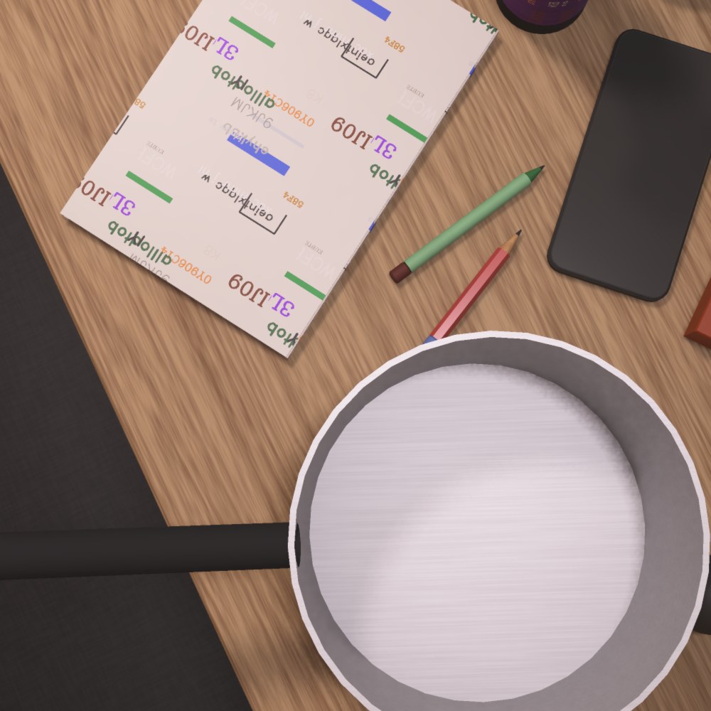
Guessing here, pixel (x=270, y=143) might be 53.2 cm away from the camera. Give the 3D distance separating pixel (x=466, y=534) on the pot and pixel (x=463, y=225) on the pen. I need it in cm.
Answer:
17.5
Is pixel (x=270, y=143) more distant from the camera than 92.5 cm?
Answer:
no
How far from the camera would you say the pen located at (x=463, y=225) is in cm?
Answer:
72.9
